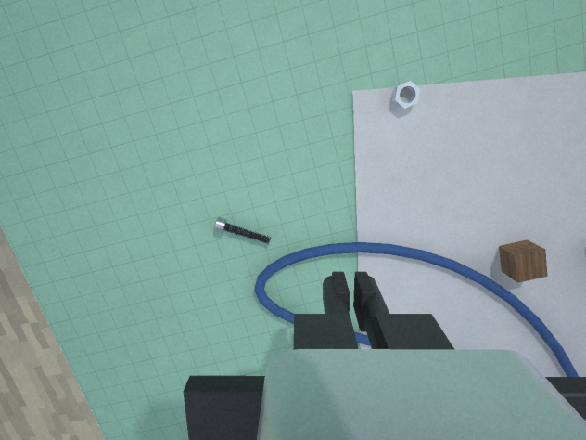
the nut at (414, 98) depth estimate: 20.4 cm
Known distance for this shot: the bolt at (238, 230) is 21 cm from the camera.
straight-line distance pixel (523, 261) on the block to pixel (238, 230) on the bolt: 15.8 cm
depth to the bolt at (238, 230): 21 cm
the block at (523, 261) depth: 19.9 cm
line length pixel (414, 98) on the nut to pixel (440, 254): 9.1 cm
